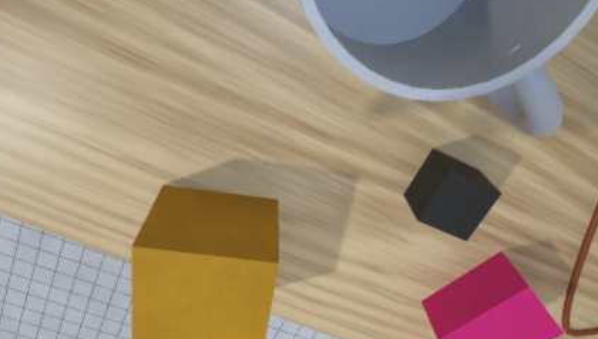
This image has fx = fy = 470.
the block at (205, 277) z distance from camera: 18cm
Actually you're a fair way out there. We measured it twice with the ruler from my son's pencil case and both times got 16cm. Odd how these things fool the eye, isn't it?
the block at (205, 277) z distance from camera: 16cm
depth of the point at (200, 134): 19cm
